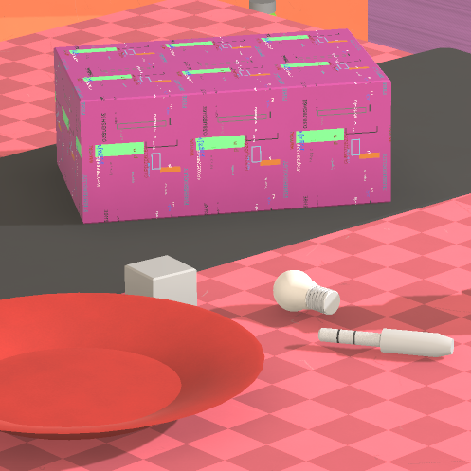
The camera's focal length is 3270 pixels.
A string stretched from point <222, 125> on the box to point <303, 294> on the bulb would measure 0.16 meters.
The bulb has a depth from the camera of 1.54 meters.
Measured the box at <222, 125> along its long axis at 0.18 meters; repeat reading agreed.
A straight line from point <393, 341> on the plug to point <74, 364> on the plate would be 0.15 meters long.
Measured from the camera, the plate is 1.48 meters away.
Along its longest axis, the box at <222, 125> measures 0.18 meters.
